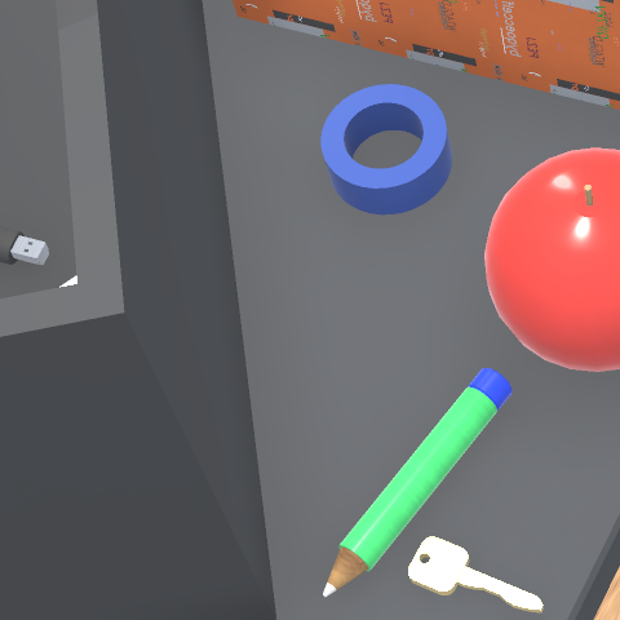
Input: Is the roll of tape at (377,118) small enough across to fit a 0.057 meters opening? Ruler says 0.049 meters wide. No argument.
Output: Yes
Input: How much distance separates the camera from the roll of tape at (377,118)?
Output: The roll of tape at (377,118) is at a depth of 0.895 meters.
